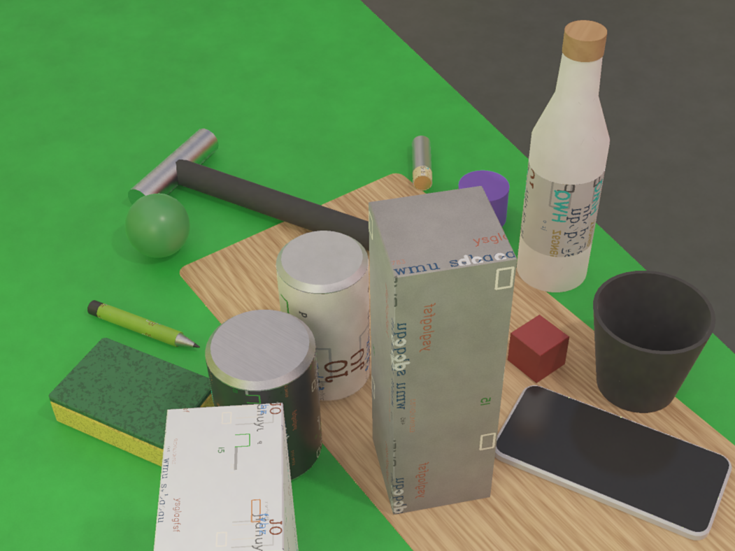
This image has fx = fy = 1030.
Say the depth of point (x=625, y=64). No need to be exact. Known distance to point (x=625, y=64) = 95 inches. No need to estimate: it's 95 inches.
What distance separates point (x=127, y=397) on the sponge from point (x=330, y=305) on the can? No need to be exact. It comes to 7 inches.
